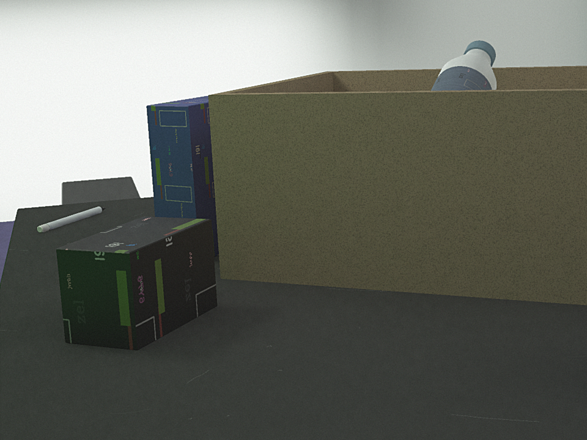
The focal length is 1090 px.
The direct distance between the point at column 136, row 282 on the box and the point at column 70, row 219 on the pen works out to 53 cm.
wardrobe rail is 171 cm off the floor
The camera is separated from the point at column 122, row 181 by 304 cm.
